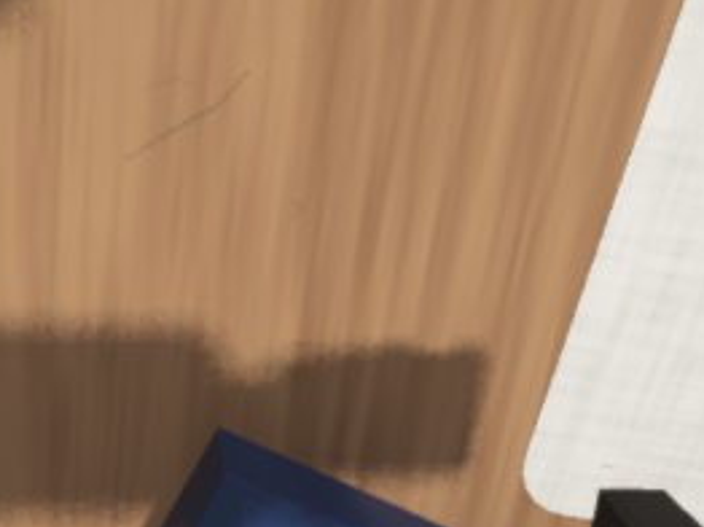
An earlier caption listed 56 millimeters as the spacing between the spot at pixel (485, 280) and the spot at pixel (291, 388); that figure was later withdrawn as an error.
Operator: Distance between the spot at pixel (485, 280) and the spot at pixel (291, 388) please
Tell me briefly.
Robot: About 47 millimeters, straight-line.
